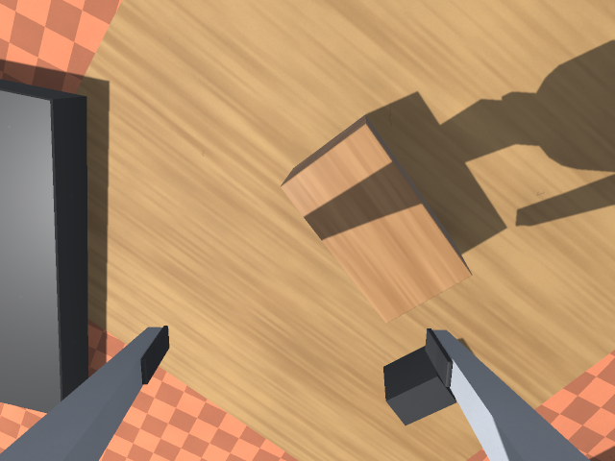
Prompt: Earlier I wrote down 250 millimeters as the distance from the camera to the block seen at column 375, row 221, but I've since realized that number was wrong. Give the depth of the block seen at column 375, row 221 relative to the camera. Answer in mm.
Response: about 194 millimeters

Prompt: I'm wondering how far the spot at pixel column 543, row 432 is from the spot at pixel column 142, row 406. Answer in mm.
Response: about 278 millimeters

